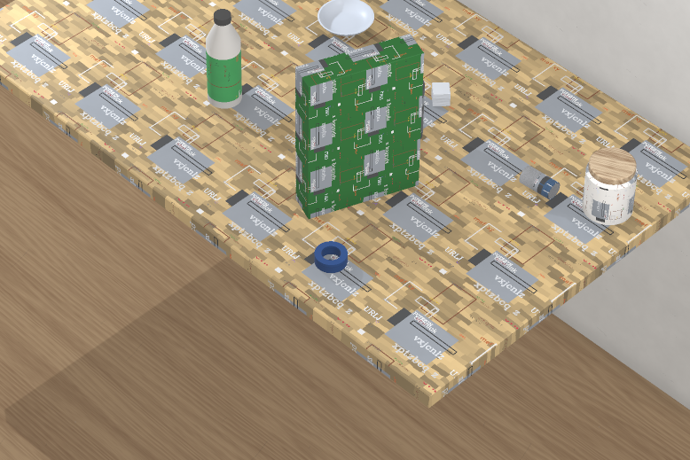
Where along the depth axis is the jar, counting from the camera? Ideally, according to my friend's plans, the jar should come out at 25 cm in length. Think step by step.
True span ~ 12.8 cm
Edge pixels: (605, 224), (614, 148)
Span in pixels = sqrt((614 - 605)**2 + (224 - 148)**2) = 77 px
Focal length ~ 2470 px
Distance = focal length * true span / span in pixels = 2470 * 12.8 / 77 = 410.6 cm
